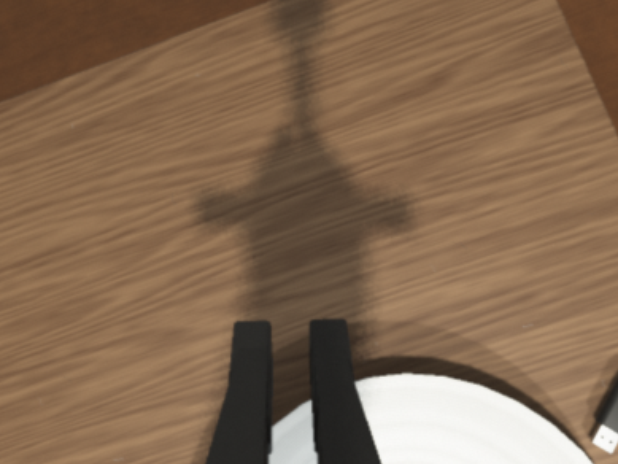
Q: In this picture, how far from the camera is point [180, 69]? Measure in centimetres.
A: 39.9
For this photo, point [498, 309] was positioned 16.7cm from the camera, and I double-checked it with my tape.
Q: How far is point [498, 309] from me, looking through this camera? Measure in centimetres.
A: 16.7
